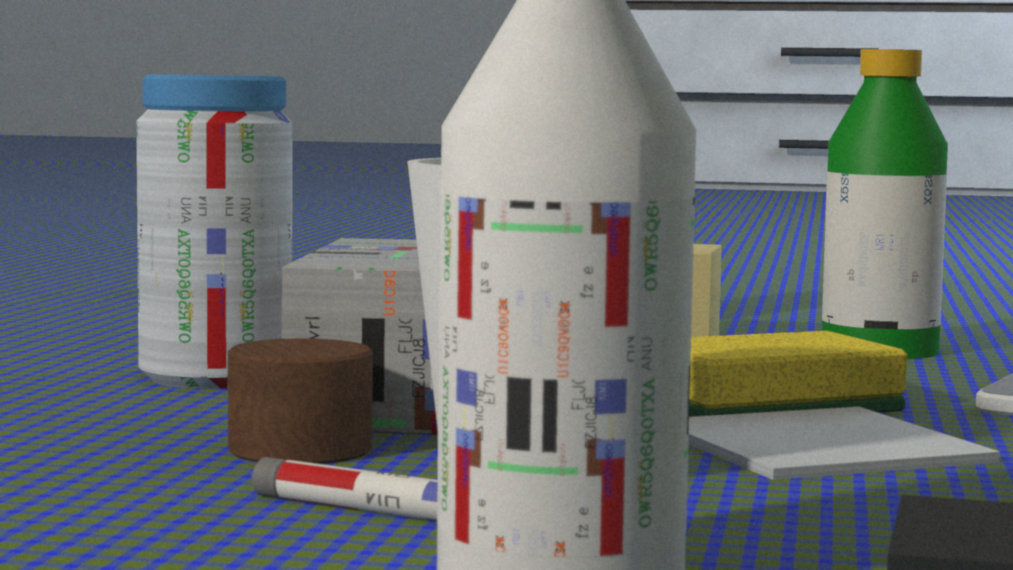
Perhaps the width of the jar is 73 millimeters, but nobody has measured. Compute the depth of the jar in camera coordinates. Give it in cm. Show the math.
Actual span ≈ 6.6 cm
Edge pixels: (137, 231), (291, 231)
Span in pixels = 291 - 137 = 154 px
Focal length ≈ 1780 px
Distance from the camera = focal length * actual span / span in pixels = 1780 * 6.6 / 154 = 76.3 cm
